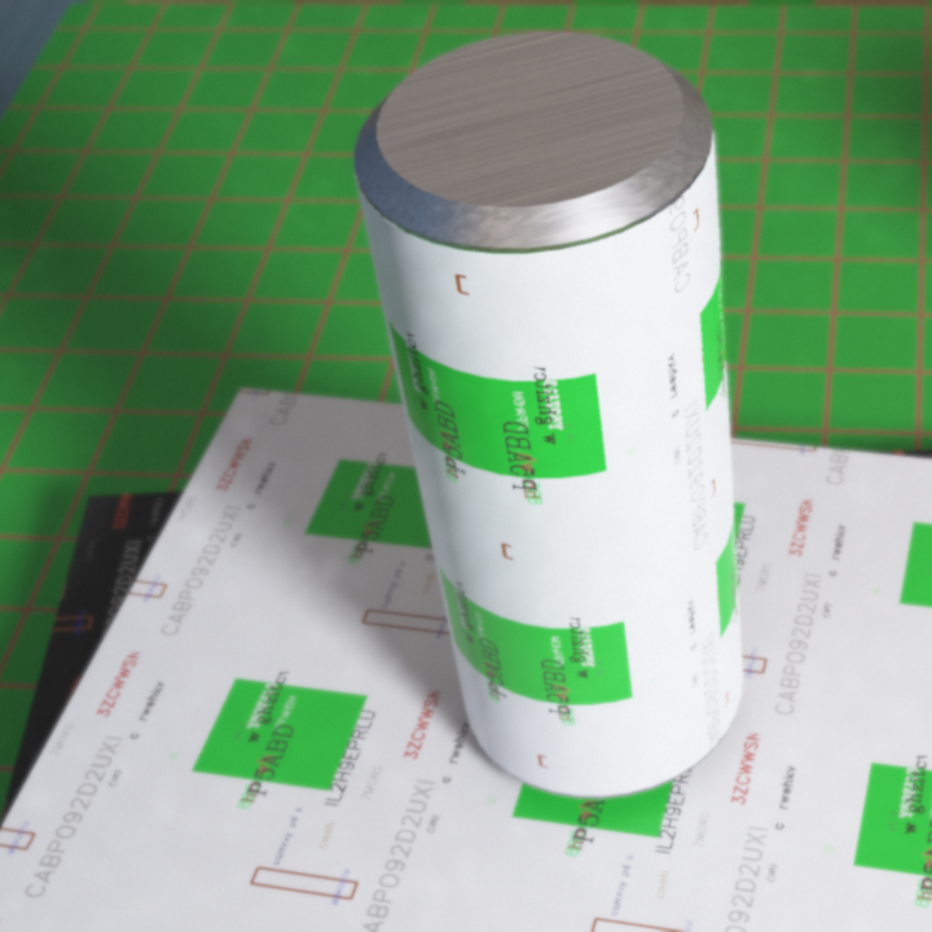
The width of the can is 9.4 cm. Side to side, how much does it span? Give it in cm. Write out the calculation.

Actual span = 9.4 cm (your figure)
Answer: 9.4 cm
